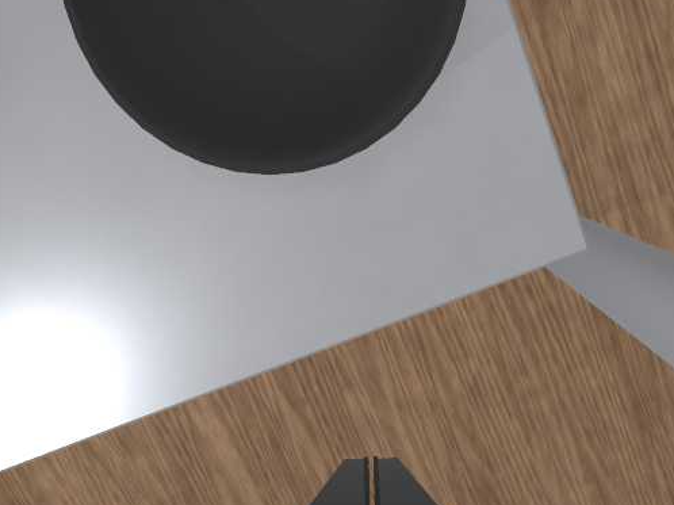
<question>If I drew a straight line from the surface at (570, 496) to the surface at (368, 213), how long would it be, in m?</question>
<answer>It's about 1.205 m.</answer>
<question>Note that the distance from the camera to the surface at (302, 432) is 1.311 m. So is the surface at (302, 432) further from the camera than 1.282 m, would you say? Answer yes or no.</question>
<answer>Yes.</answer>
